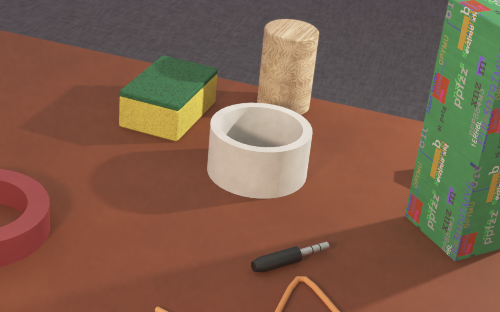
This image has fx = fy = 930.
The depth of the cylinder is 94 cm.
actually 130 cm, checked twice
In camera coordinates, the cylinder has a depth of 130 cm.
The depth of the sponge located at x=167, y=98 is 124 cm.
